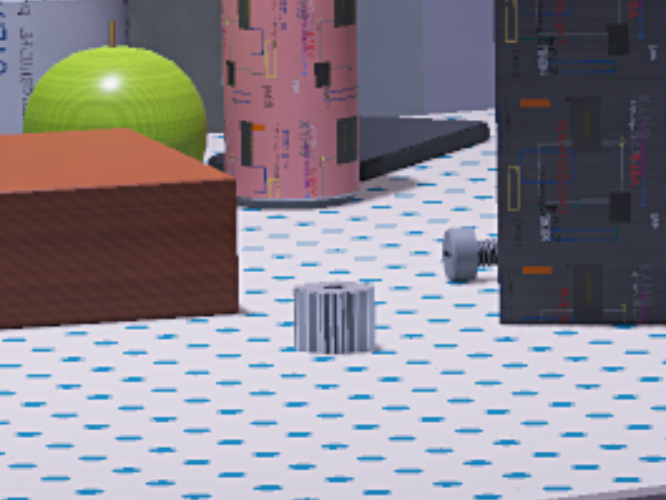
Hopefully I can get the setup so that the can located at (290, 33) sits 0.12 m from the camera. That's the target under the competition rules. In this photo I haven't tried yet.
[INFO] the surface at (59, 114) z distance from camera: 2.01 m.
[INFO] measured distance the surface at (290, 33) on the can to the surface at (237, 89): 0.03 m.
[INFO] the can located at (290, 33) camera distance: 2.04 m.
